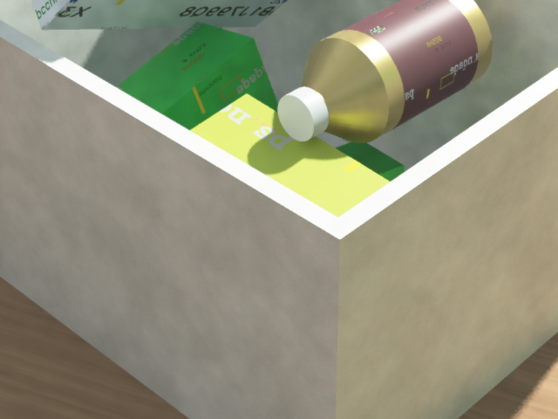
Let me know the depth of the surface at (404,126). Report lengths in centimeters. 104.7 centimetres.
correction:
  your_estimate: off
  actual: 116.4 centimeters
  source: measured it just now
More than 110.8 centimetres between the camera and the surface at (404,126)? Yep.
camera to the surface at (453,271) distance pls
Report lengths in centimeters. 86.8 centimetres.
